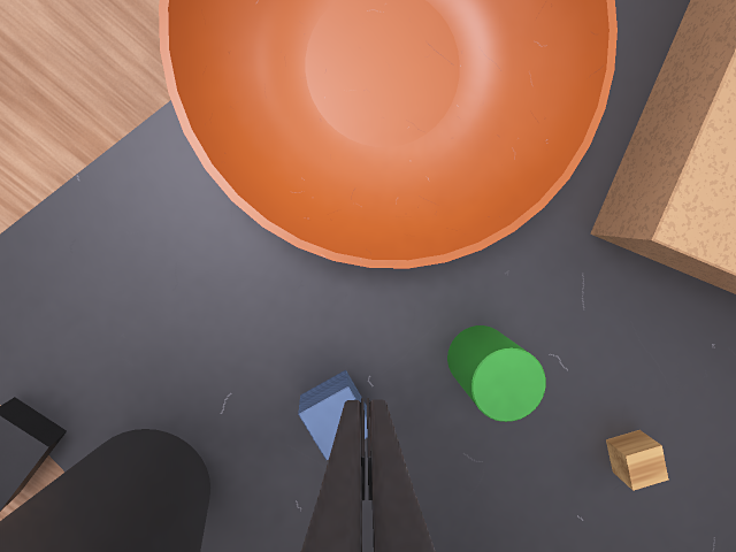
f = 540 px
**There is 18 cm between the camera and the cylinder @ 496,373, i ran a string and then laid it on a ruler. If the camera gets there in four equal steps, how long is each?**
4.5 cm

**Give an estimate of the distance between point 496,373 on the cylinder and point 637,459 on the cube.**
about 8.1 cm

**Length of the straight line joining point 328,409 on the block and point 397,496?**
about 9.9 cm

